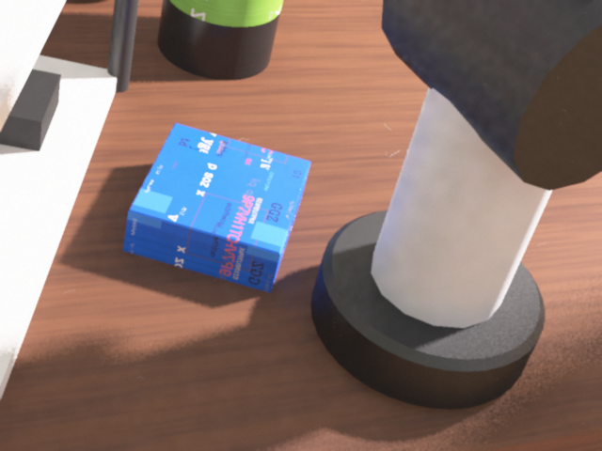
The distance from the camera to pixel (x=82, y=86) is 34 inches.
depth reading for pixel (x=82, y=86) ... 34 inches
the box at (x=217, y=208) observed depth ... 29.4 inches
